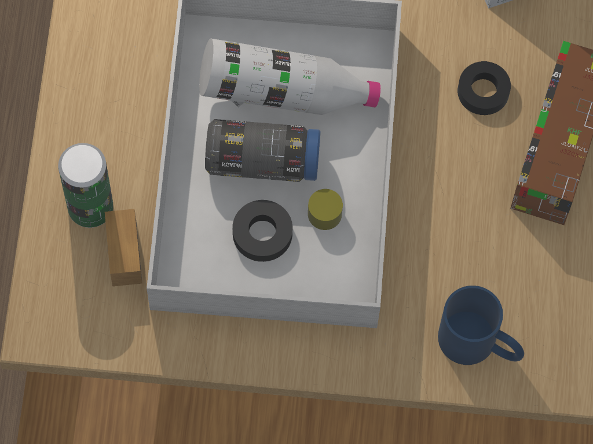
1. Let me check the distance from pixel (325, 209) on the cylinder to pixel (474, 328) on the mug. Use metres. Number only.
0.22
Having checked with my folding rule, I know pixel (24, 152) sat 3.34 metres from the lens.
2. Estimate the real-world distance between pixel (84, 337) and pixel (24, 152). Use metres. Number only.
0.75
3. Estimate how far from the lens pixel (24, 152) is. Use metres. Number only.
3.34
